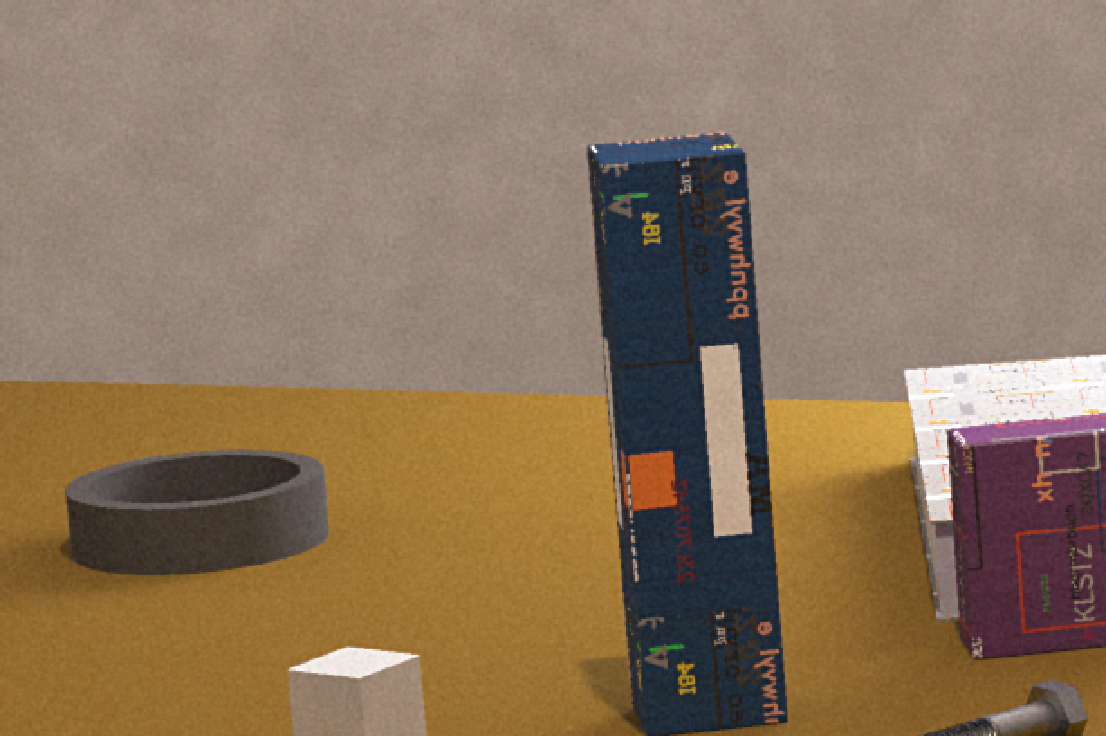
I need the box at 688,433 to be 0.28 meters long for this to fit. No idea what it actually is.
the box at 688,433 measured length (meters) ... 0.18
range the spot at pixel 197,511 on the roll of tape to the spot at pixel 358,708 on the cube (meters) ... 0.29
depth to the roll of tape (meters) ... 2.2
